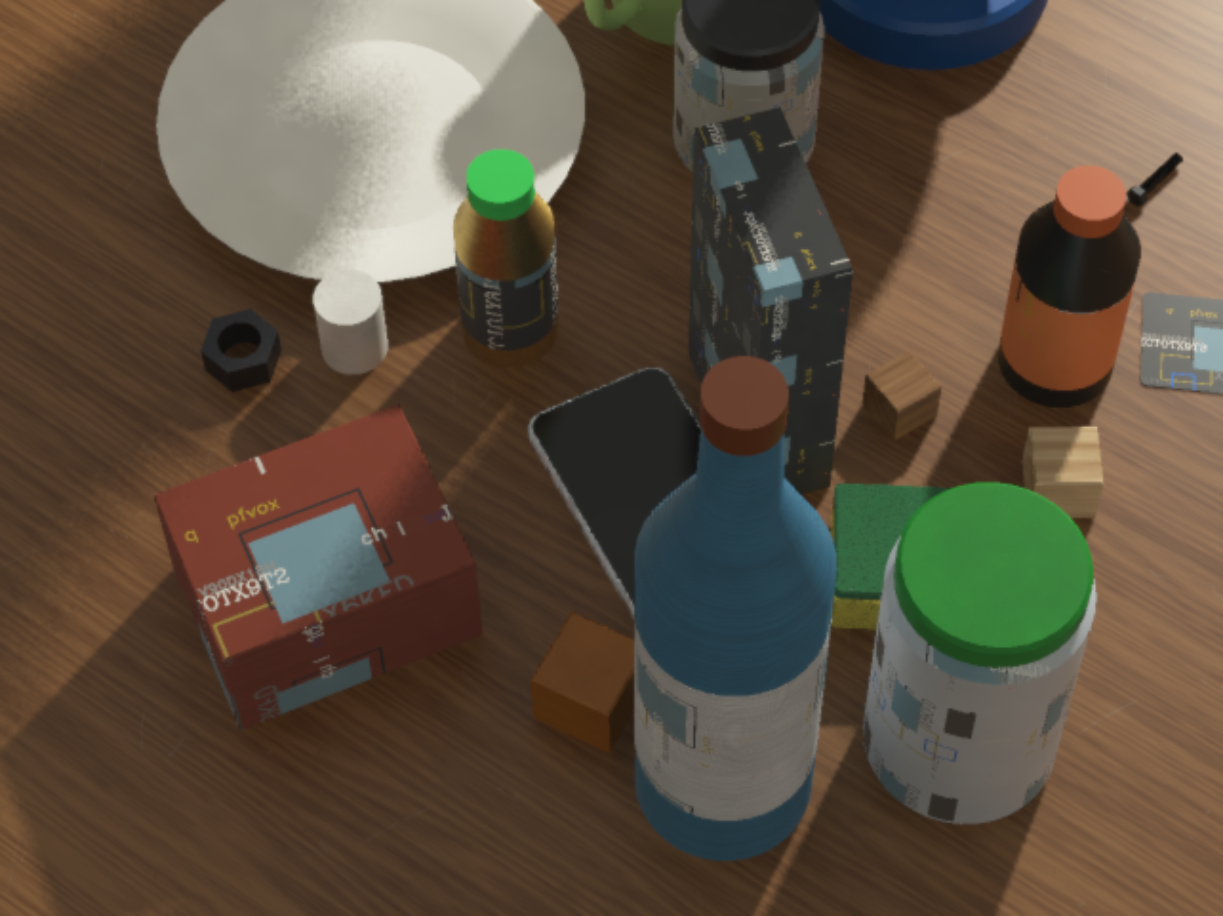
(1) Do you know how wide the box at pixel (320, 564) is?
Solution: 11.6 cm
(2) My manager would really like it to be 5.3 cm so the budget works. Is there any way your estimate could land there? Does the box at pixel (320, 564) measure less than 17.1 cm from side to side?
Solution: Yes
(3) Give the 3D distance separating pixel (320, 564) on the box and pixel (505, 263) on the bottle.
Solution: 16.3 cm
